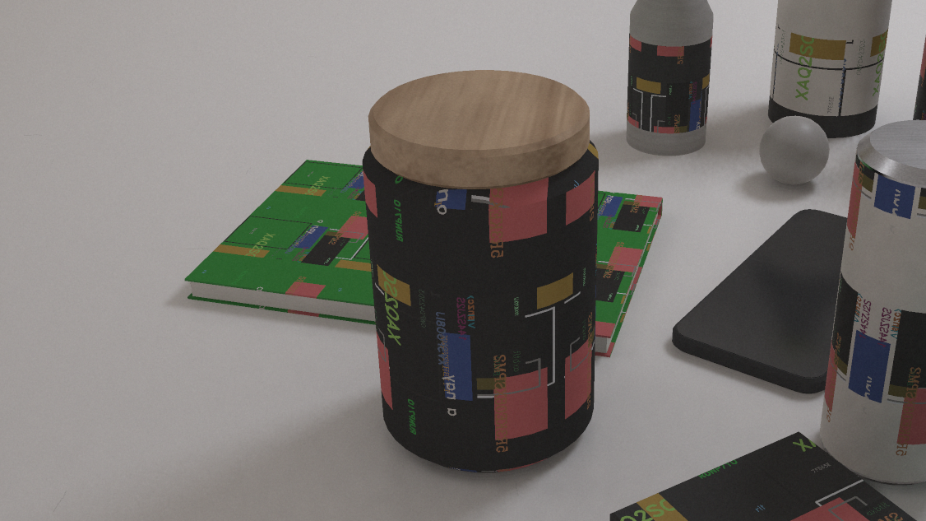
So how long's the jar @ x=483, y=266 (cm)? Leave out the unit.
15.6
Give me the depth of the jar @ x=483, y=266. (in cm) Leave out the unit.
42.2
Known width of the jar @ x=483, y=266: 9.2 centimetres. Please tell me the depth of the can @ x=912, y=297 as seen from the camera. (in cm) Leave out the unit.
45.7
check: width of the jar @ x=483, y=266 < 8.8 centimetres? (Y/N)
N
